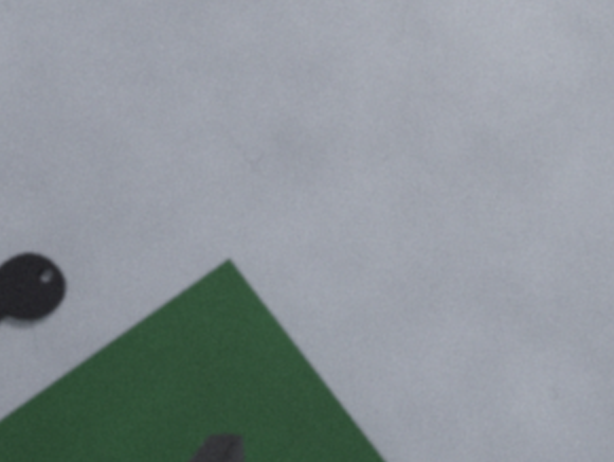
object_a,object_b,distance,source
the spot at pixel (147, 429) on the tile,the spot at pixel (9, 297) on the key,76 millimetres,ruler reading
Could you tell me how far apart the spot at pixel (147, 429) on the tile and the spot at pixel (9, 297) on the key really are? I get 76 millimetres.
